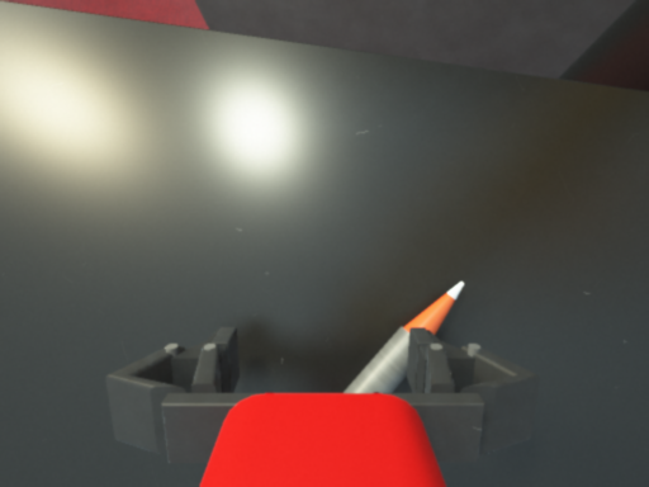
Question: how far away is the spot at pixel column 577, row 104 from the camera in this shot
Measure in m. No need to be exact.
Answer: 0.2

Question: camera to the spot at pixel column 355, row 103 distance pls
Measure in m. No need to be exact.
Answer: 0.21

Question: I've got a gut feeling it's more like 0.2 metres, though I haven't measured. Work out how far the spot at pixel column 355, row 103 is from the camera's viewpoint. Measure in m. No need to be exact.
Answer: 0.21

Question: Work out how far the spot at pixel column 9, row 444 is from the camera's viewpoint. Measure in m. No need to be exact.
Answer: 0.19

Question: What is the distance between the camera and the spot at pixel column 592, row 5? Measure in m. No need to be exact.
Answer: 0.52

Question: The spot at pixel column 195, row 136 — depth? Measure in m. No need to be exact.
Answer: 0.21

